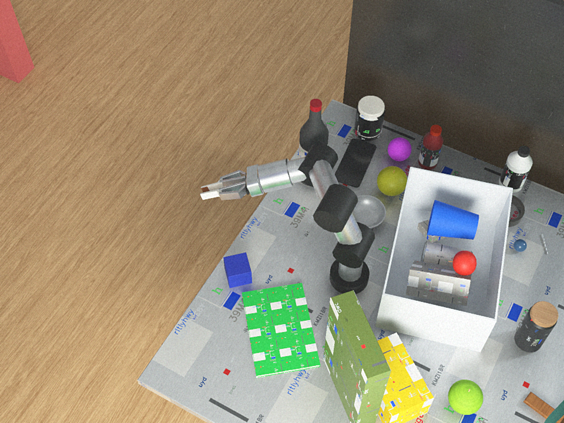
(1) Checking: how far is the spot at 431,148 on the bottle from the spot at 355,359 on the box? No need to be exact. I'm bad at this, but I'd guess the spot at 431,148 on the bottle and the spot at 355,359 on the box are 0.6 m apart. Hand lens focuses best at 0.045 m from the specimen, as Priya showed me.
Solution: 0.8 m
